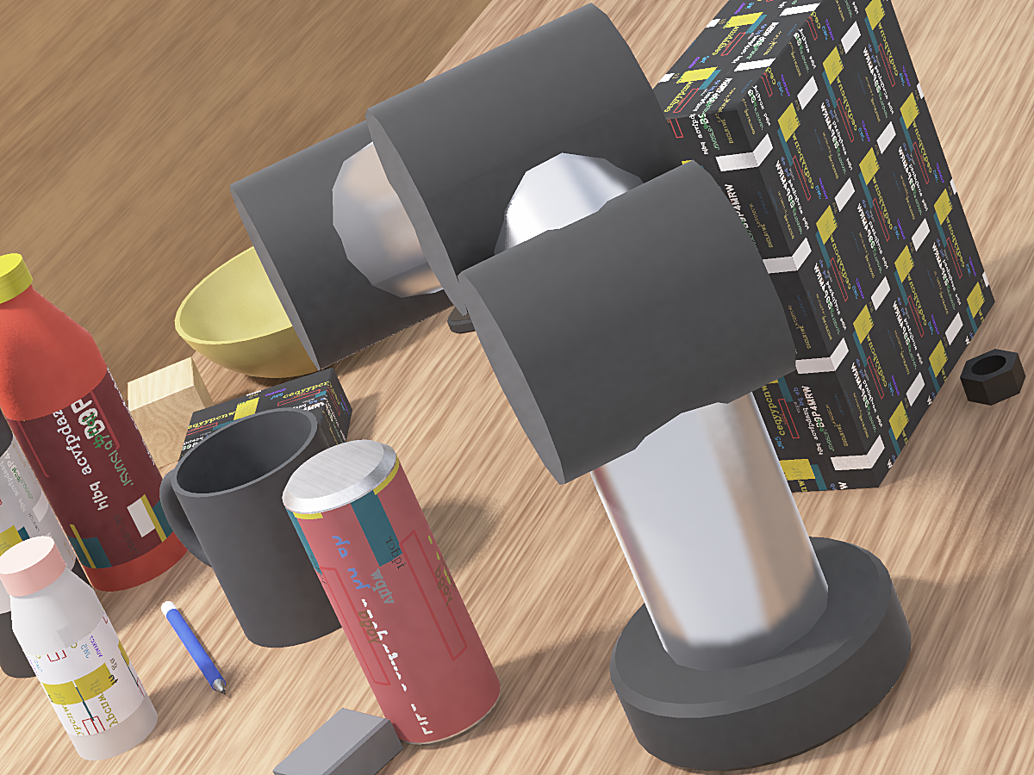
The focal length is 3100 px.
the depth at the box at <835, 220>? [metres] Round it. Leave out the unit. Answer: 1.4
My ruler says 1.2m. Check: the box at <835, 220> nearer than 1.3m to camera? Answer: yes
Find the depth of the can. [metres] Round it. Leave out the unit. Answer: 1.1
